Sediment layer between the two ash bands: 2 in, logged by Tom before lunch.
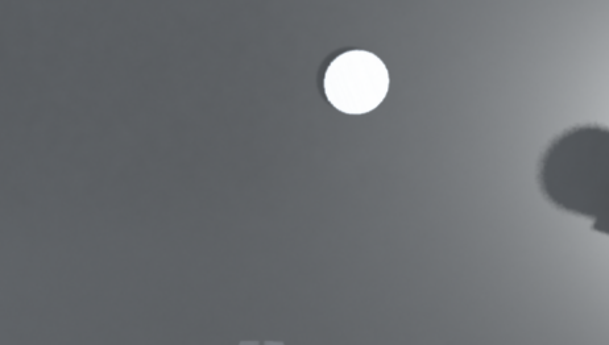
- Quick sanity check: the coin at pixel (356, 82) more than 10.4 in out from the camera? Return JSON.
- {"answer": false}
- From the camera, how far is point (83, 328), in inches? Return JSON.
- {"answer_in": 9.3}
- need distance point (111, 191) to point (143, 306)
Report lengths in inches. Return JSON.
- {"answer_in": 1.5}
